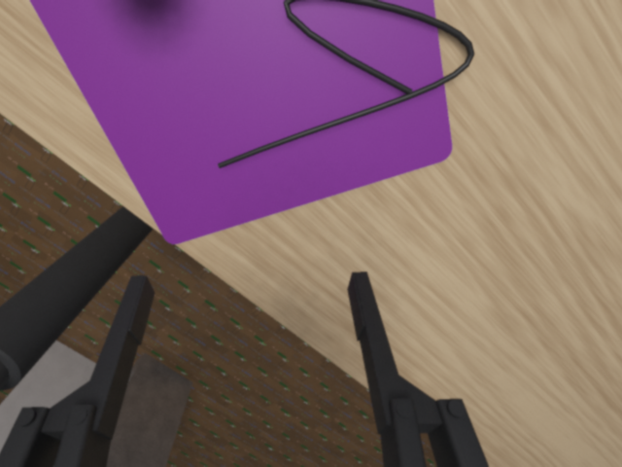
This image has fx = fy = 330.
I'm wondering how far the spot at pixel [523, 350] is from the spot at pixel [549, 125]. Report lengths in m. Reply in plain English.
I get 0.261 m.
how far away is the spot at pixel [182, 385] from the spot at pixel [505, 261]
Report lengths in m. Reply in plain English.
I'd say 1.77 m.
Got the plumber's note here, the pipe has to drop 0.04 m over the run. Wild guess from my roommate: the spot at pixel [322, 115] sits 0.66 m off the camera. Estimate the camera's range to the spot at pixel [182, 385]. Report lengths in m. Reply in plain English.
Approximately 1.687 m.
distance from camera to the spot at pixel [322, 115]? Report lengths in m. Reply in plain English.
0.285 m.
